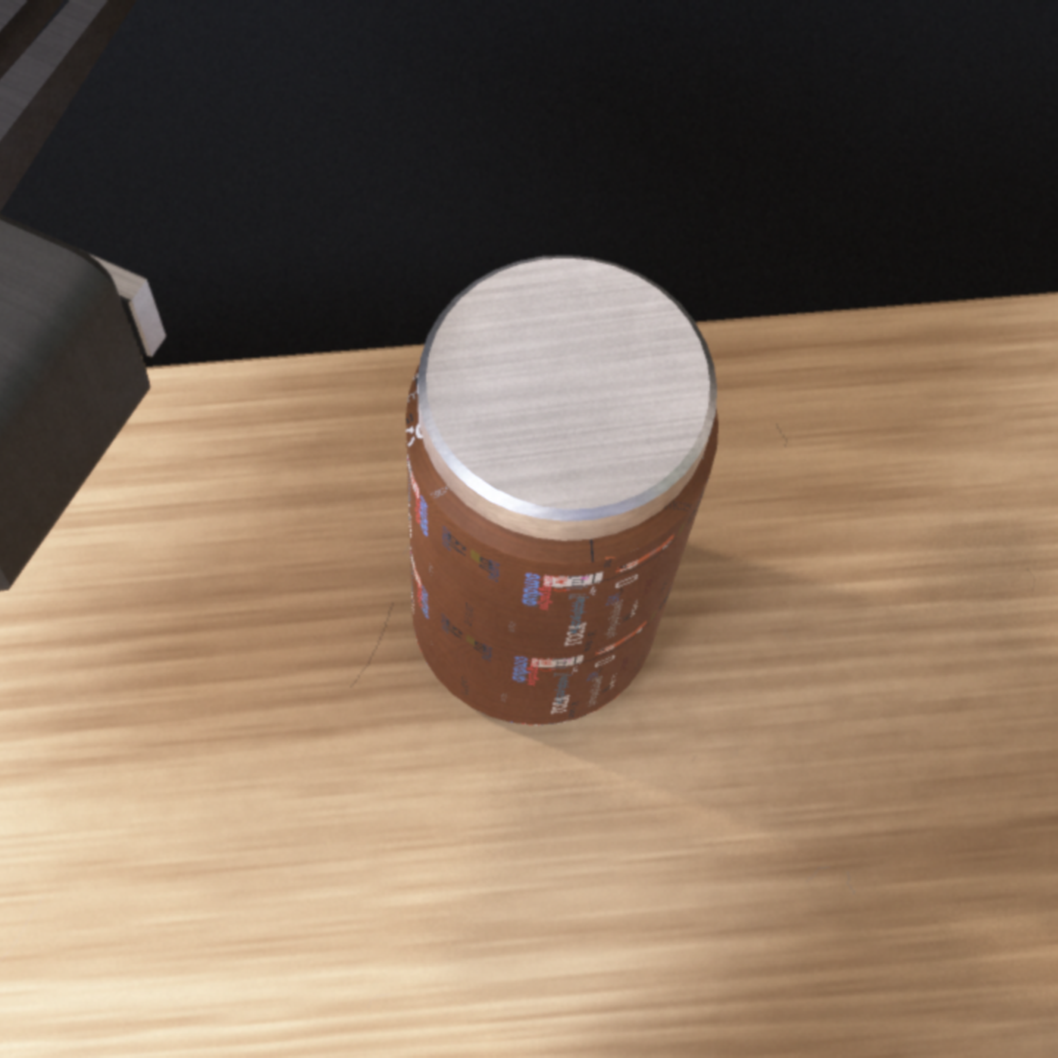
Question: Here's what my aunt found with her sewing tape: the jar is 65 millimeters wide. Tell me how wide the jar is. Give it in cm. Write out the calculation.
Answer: Real size ≈ 6.5 cm (given)
No estimate is needed, so the answer is 6.5 cm.
